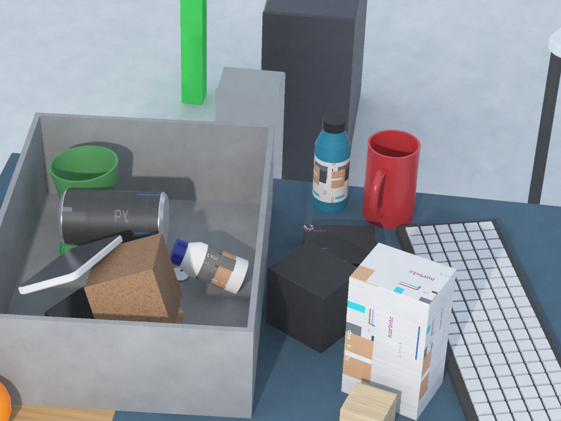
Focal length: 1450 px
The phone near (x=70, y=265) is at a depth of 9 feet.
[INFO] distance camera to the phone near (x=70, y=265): 9 feet
